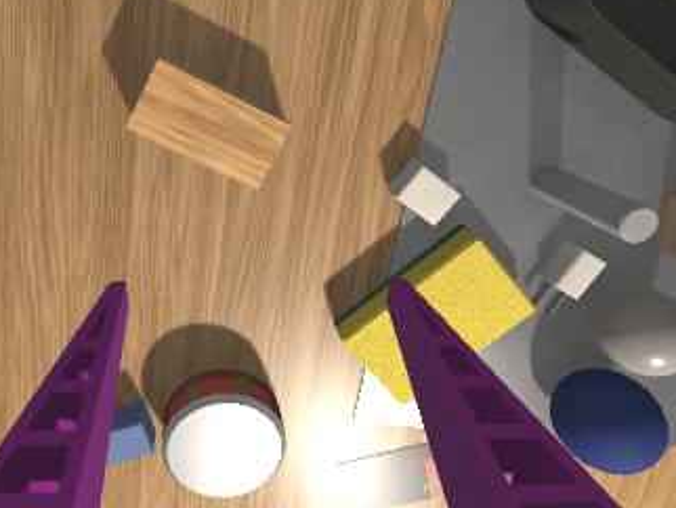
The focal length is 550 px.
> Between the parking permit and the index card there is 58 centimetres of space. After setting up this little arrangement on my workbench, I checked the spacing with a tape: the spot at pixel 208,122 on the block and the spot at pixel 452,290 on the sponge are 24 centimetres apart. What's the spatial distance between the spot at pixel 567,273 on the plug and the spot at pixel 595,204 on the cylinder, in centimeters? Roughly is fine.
10 centimetres
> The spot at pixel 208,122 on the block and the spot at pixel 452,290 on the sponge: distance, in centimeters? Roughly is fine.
24 centimetres
